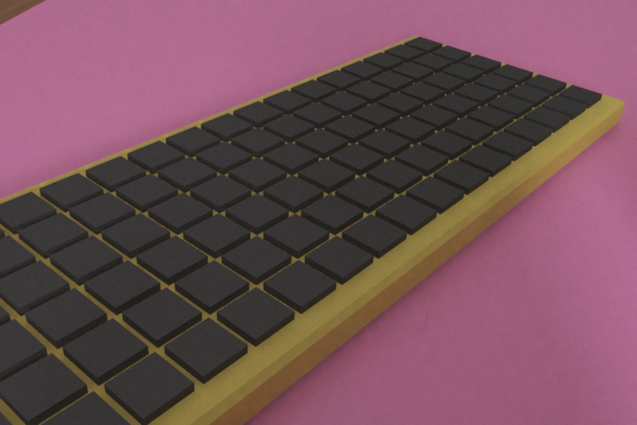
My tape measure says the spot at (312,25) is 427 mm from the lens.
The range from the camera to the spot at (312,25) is 427 mm.
